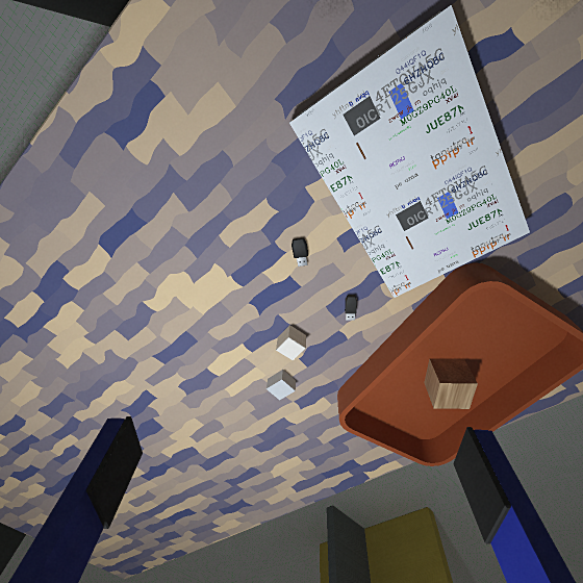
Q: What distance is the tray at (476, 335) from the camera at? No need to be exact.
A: 47 cm.
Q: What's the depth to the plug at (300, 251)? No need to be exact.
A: 42 cm.
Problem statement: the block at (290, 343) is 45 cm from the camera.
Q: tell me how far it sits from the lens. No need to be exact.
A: 45 cm.
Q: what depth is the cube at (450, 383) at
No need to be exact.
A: 44 cm.
